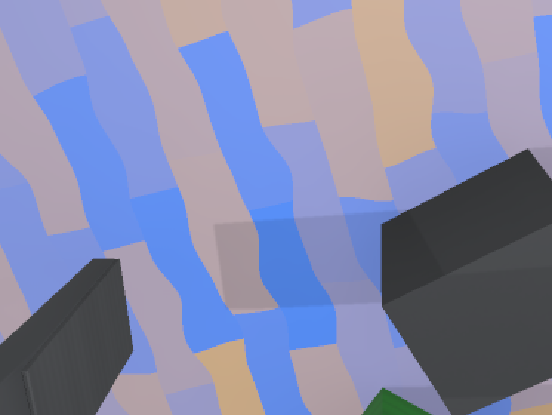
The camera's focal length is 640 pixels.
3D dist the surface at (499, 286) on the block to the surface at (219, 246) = 0.06 m
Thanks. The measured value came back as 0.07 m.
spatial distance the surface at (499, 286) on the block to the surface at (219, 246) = 0.07 m
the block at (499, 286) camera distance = 0.11 m
